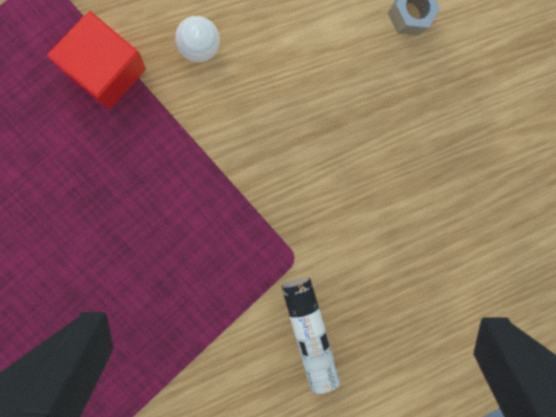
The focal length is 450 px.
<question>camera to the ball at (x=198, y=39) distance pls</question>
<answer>approx. 24 cm</answer>
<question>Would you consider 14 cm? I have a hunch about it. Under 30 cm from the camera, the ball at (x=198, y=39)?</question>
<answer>yes</answer>
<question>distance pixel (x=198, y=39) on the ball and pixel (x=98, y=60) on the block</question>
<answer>approx. 5 cm</answer>
